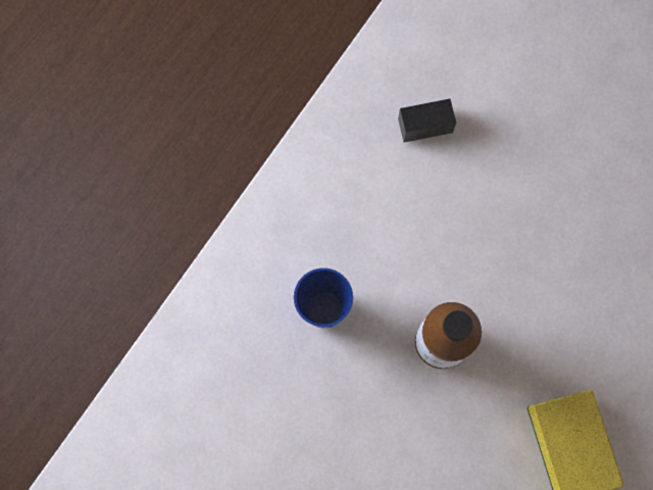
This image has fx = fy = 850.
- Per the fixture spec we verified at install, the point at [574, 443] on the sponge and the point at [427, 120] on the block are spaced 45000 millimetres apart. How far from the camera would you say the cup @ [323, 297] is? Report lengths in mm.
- 1035 millimetres
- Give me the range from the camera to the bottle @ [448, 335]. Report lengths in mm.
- 878 millimetres
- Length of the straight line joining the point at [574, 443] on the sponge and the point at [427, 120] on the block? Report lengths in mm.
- 45000 millimetres can't be right. It looks like about 418 millimetres.
